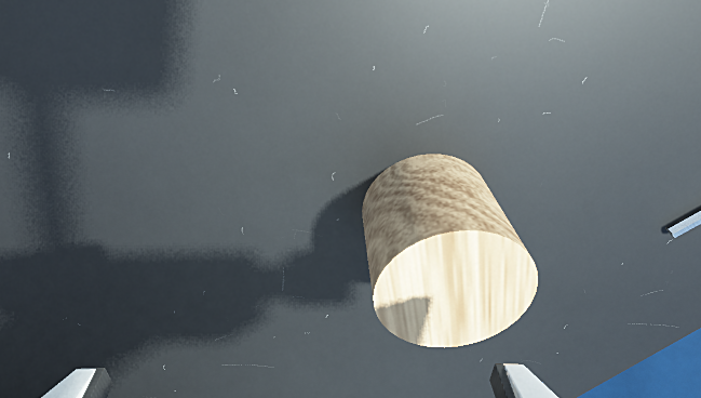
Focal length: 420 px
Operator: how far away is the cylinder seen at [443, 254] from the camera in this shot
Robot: Approximately 14.5 cm.
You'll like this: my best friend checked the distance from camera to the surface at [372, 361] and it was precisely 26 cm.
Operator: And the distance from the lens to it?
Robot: You said it's 26 cm.
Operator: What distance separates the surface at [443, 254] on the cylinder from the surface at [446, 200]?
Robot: 2 cm
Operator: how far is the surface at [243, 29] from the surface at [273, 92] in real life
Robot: 2.5 cm
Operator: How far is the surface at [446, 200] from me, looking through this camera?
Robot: It's 15.2 cm away.
